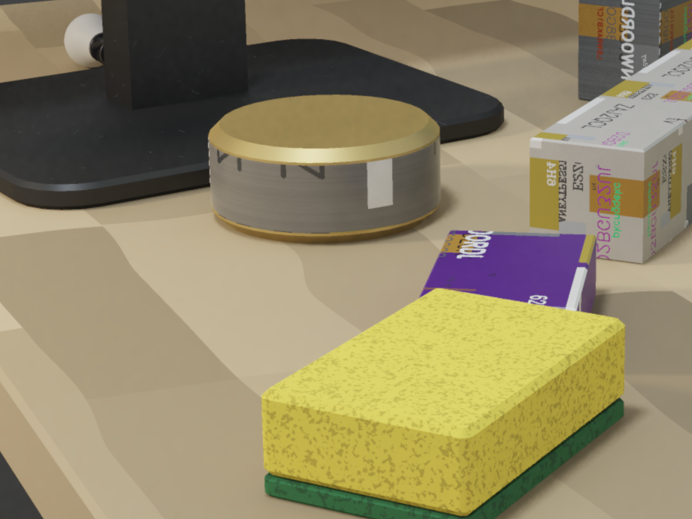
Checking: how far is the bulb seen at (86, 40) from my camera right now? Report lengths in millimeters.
1100mm
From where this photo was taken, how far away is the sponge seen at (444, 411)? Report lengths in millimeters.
618mm
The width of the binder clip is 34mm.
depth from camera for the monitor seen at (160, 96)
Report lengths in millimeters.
1006mm
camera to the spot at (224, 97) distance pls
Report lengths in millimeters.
1018mm
